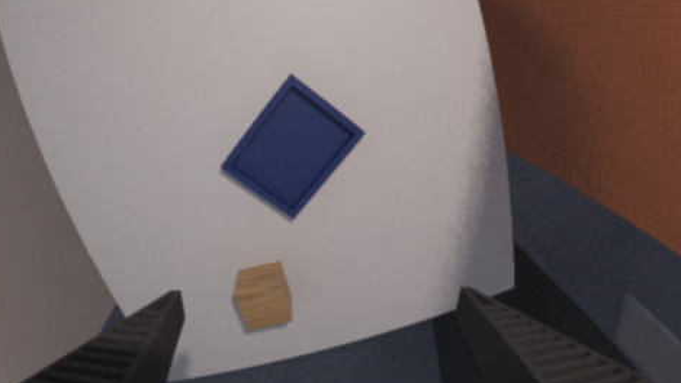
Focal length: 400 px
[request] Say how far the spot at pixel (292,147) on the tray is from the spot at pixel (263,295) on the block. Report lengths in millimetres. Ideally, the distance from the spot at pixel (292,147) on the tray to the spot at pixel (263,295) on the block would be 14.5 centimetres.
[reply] They're about 159 millimetres apart.
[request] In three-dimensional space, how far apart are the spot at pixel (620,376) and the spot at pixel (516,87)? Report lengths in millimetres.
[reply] Approximately 890 millimetres.
